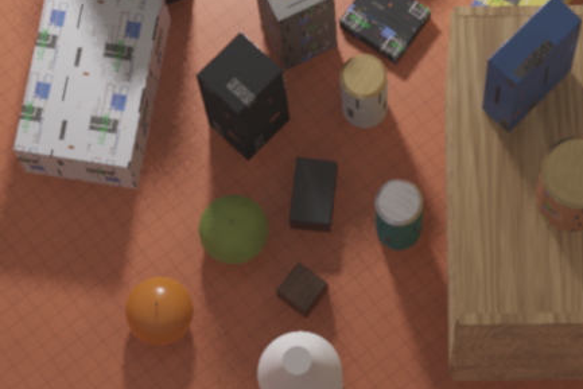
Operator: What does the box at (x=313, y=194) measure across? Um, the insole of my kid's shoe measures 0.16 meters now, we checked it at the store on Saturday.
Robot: That'd be about 0.05 meters.
